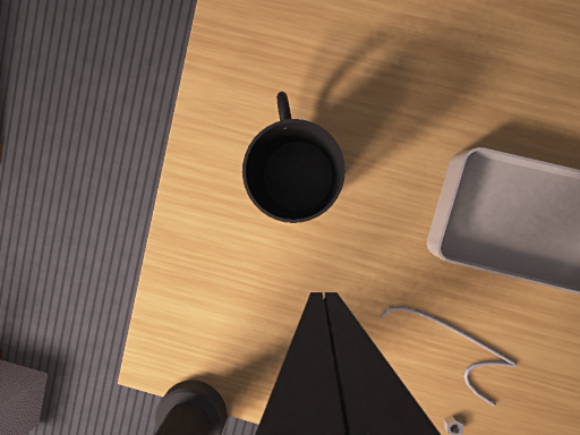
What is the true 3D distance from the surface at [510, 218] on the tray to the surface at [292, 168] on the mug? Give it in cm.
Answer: 26.1 centimeters.
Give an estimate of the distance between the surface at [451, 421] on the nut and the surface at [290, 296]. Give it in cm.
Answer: 25.1 centimeters.
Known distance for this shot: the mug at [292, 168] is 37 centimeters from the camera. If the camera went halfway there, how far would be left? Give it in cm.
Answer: 18.5 centimeters.
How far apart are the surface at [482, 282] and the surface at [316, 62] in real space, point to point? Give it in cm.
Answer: 32.8 centimeters.
